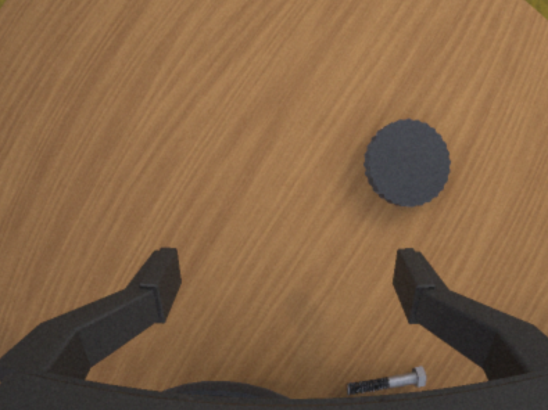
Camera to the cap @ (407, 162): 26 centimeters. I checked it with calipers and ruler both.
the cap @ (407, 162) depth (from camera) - 26 centimeters
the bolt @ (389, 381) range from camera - 27 centimeters
